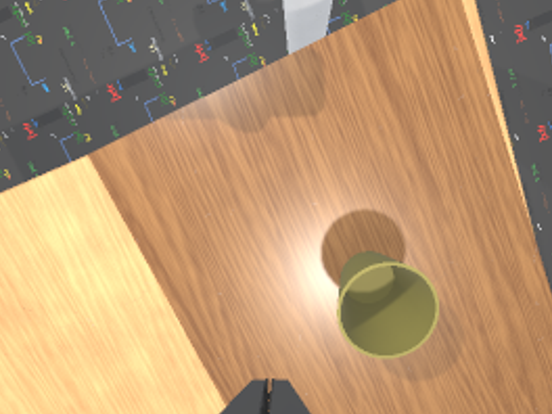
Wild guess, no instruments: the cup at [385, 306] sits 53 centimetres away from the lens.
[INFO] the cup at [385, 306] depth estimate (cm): 44.6
